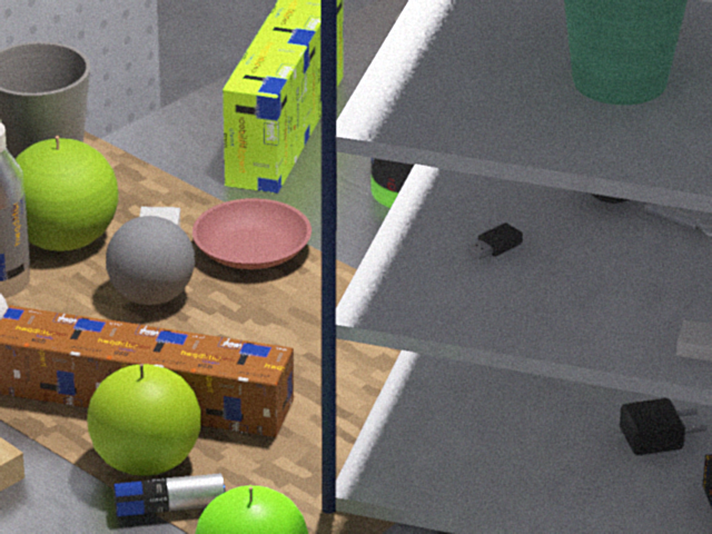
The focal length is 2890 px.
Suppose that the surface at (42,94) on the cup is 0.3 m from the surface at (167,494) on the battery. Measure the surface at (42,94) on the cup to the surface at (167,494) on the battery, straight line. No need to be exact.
0.3 m.
